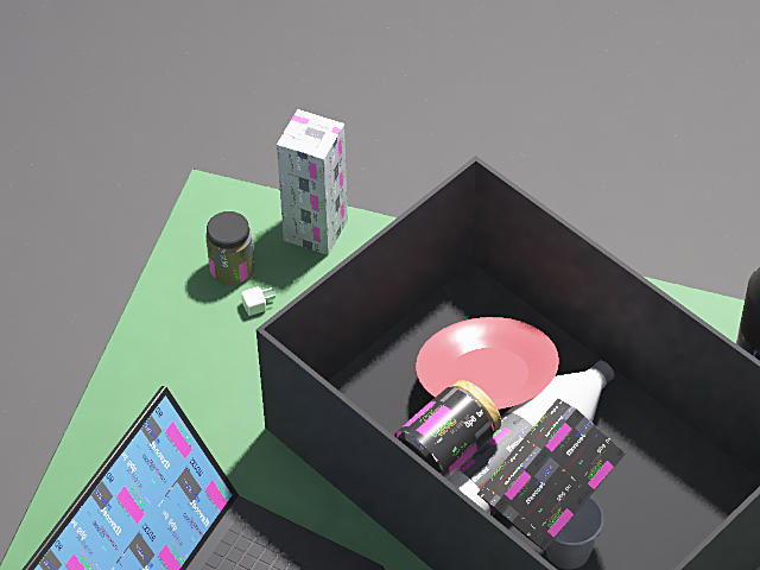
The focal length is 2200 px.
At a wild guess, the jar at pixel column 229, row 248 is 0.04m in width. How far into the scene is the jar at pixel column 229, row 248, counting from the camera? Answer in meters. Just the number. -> 3
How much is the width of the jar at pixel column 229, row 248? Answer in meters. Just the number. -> 0.06
